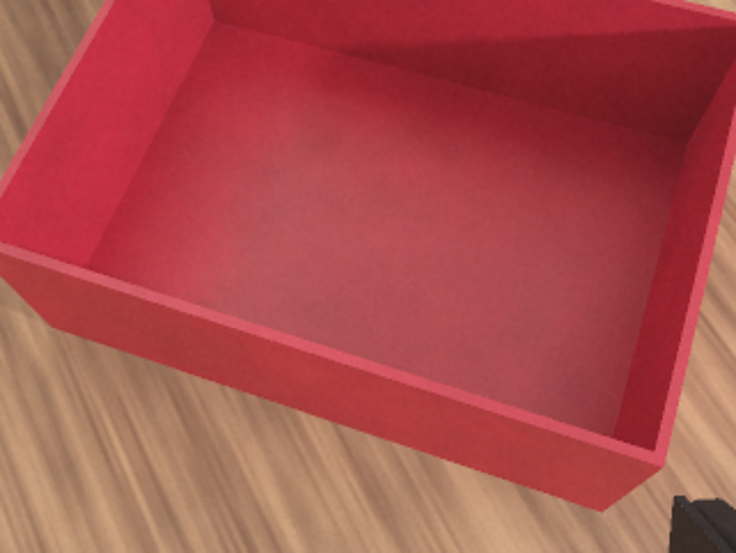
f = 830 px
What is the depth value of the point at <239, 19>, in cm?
32.6cm
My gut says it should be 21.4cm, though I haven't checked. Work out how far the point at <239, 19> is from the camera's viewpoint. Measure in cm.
32.6cm
